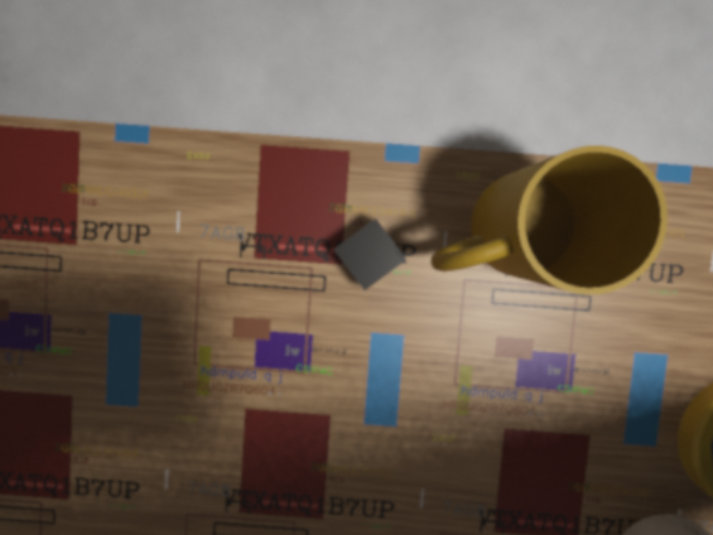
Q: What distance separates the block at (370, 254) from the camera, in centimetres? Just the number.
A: 36.4
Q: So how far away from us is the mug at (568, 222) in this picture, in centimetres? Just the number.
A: 38.4
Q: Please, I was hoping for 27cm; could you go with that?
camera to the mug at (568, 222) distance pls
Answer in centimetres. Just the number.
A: 38.4
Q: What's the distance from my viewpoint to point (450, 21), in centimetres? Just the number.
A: 38.3
